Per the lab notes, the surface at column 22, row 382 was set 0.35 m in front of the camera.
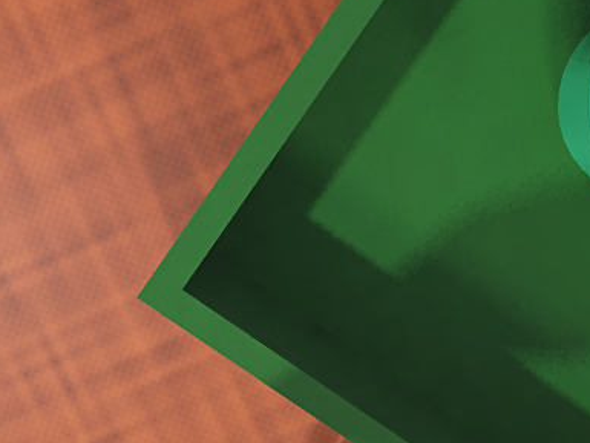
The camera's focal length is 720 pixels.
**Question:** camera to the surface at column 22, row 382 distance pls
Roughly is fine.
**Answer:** That's 0.35 m.

